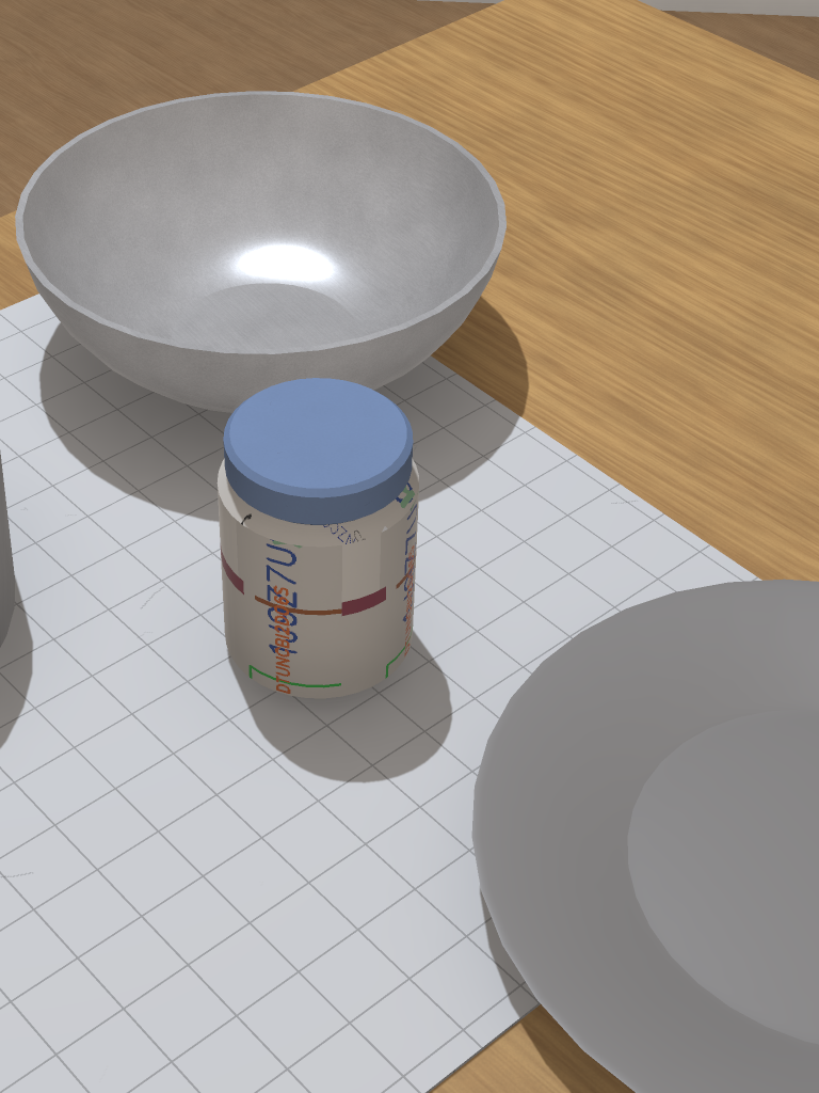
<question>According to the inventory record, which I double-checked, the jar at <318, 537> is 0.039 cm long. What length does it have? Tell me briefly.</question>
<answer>That 0.039 cm doesn't fit this picture. I'd estimate 10.7 cm.</answer>
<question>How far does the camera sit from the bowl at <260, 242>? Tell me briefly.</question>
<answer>The camera is 82.3 cm from the bowl at <260, 242>.</answer>
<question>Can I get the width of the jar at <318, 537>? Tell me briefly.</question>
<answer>6.4 cm wide.</answer>
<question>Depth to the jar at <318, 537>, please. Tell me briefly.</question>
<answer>58 cm, roughly.</answer>
